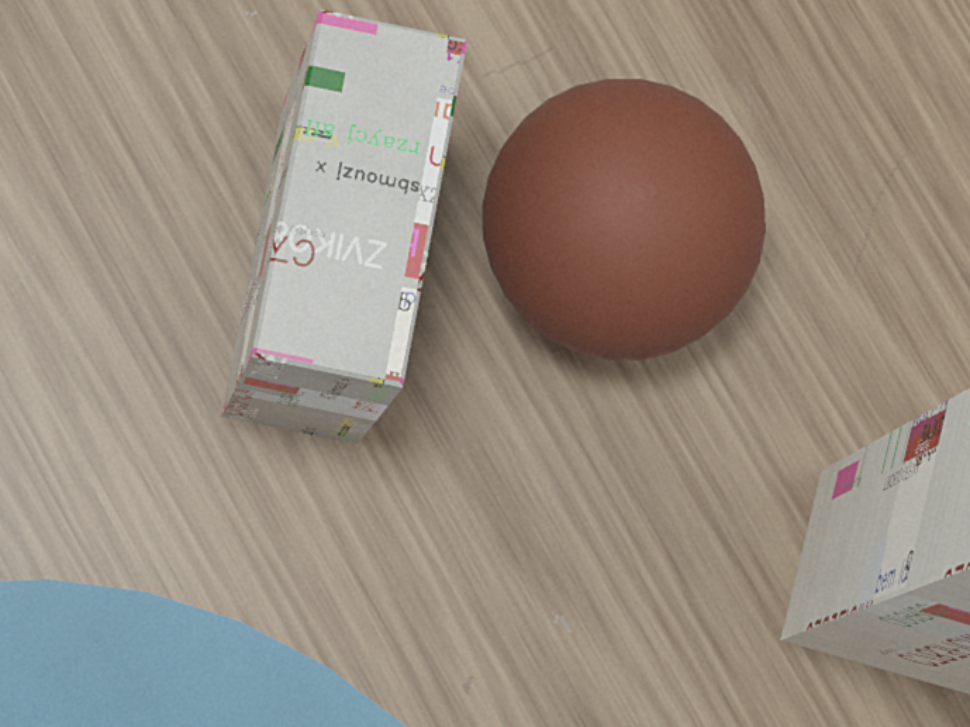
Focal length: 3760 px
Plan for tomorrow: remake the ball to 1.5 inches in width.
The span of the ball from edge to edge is 2.2 inches.
